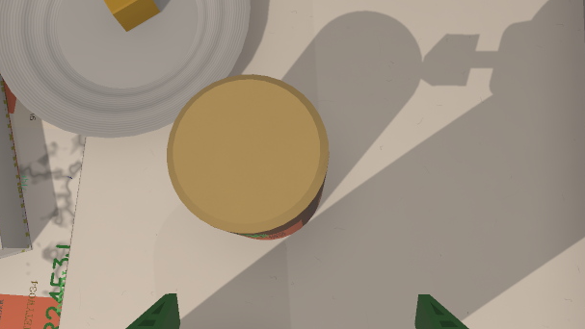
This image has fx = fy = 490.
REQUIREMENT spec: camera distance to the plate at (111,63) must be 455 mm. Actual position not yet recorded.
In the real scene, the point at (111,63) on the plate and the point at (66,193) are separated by 95 mm, point to point.
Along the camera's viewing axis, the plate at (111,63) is 340 mm out.
